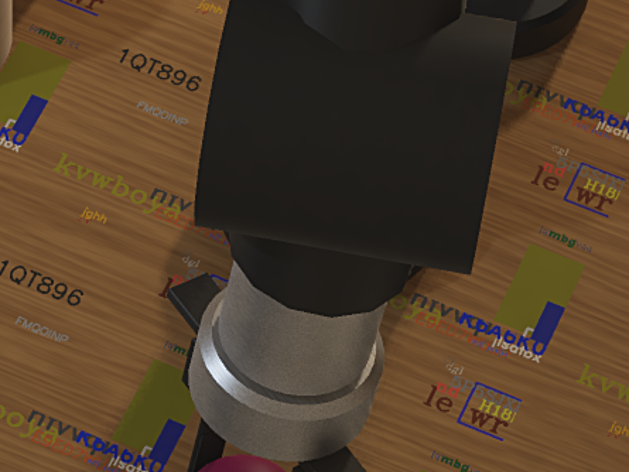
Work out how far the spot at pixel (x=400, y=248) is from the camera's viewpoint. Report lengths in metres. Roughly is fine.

1.3 m

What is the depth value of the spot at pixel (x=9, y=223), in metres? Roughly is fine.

2 m

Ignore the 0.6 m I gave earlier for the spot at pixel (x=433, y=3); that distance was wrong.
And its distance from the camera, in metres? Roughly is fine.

1.3 m

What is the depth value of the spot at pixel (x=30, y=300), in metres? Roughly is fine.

2 m

